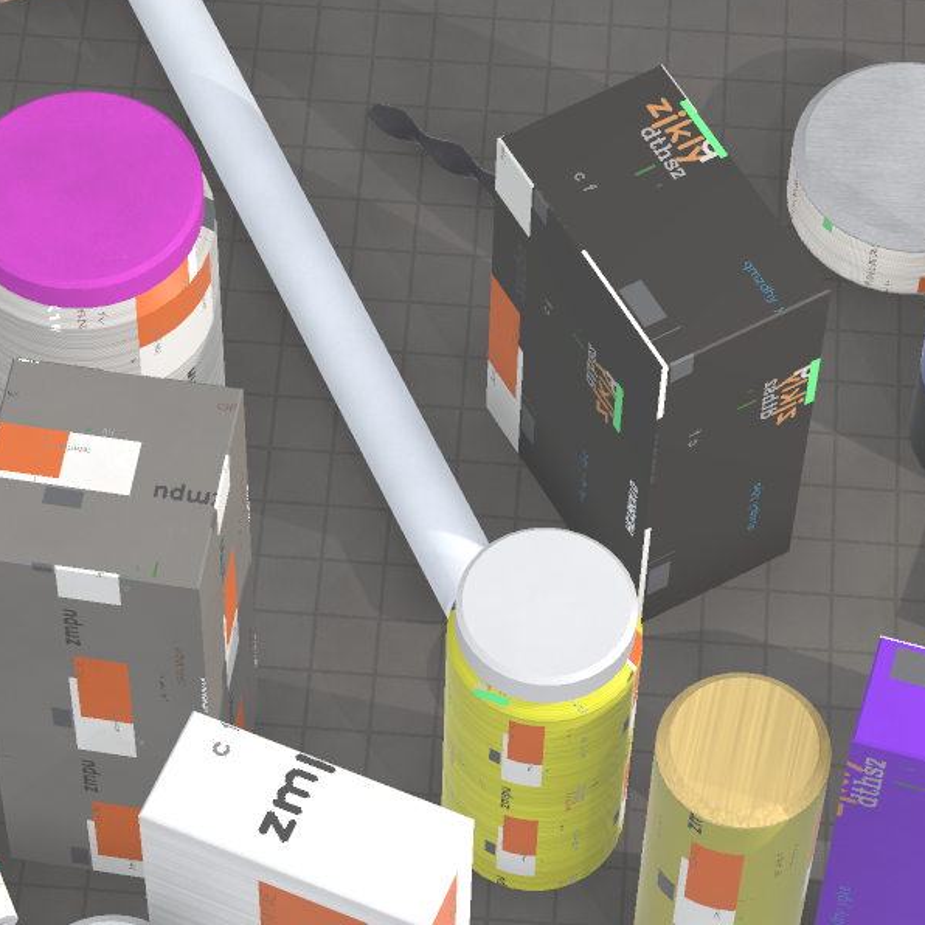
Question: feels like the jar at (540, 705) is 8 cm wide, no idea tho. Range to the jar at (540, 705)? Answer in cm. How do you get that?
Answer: Real size ≈ 5.9 cm
Endpoints: (444, 706), (633, 711)
Size in the image = √((633 - 444)² + (711 - 706)²) = 189 px
Focal length ≈ 4130 px
Distance from the camera = focal length · real size / size in the image = 4130 · 5.9 / 189 = 128.9 cm
